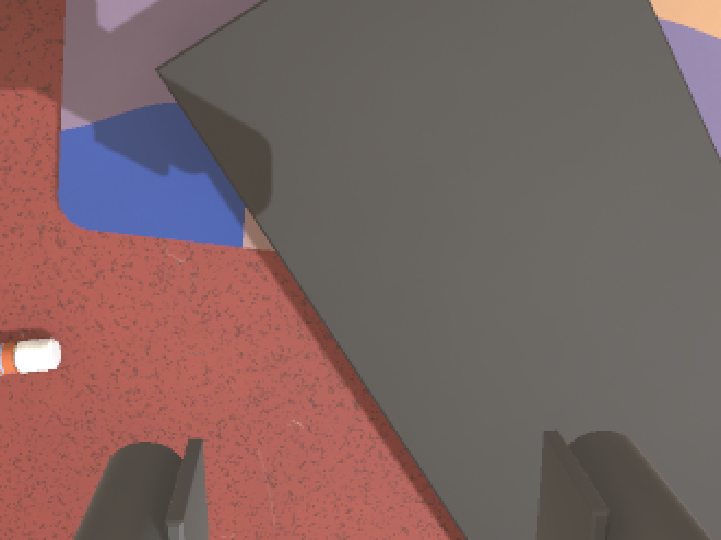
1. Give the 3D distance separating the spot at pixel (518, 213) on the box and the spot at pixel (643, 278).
41 mm
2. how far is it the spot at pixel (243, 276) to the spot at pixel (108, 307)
42 mm
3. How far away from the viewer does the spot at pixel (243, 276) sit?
219 mm
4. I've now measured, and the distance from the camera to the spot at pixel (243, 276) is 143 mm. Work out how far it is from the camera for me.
143 mm
